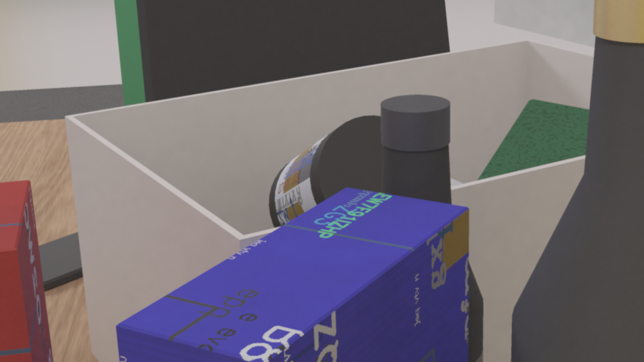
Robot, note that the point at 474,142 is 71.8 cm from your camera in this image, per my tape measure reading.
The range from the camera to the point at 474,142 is 71.8 cm.
